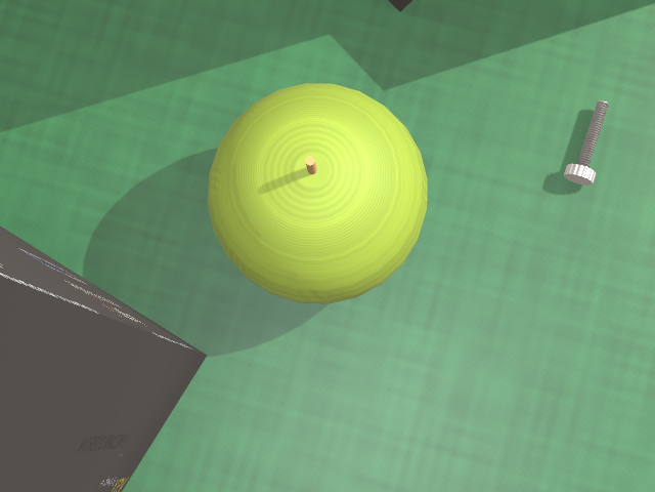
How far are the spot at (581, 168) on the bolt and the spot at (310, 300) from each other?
They're about 9.9 cm apart.
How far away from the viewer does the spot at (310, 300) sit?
29.7 cm or so.
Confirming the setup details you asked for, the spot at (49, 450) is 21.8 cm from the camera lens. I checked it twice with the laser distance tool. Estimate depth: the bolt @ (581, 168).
Depth: 32.5 cm.
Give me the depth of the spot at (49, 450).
The camera is 21.8 cm from the spot at (49, 450).
